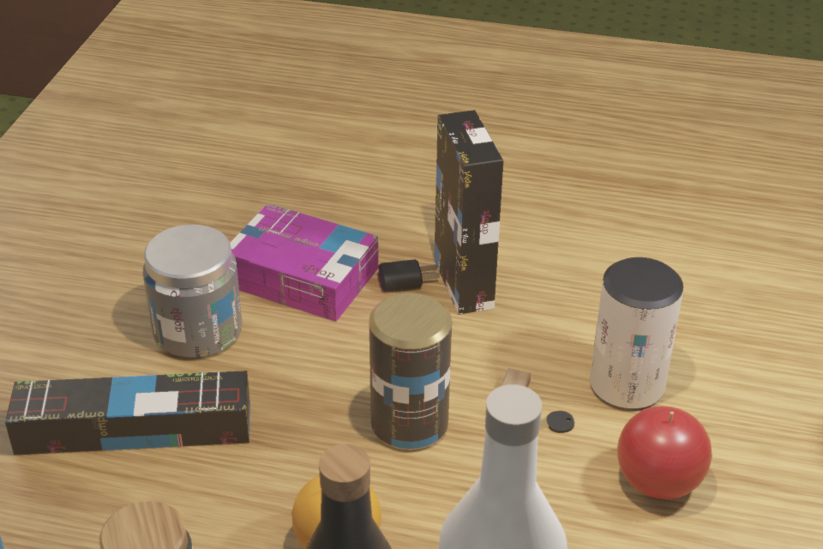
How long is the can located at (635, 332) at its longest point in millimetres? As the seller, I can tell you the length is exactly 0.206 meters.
206
